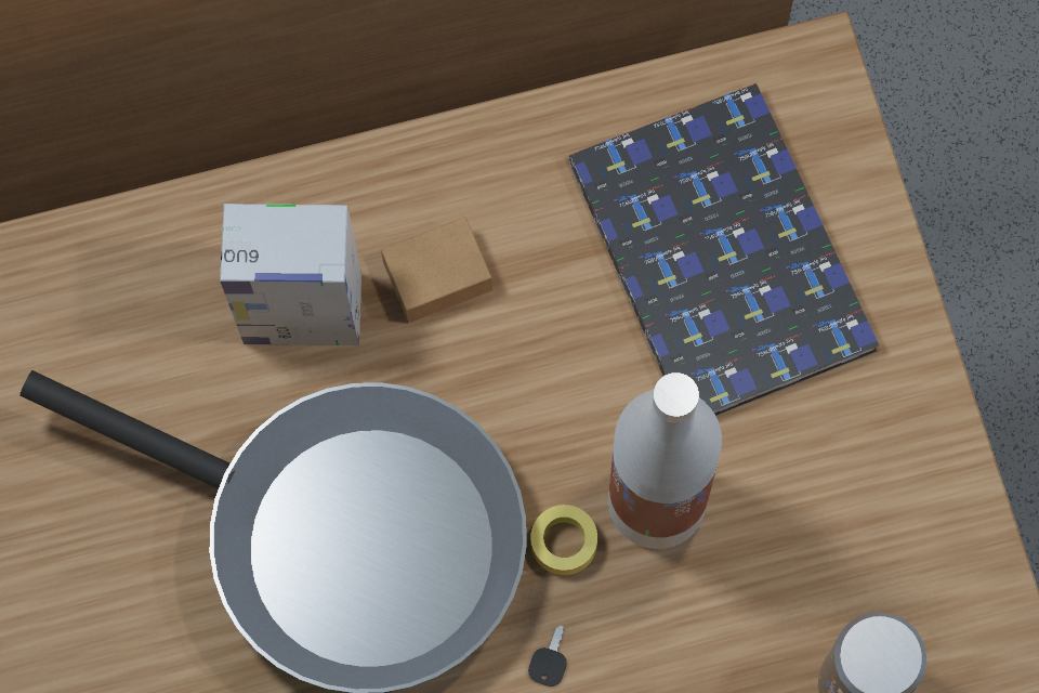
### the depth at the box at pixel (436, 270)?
2.04 m.

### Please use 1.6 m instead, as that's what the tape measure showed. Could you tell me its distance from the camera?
1.6 m.

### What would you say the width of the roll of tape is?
0.04 m.

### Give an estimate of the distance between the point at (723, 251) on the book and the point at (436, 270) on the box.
0.18 m.

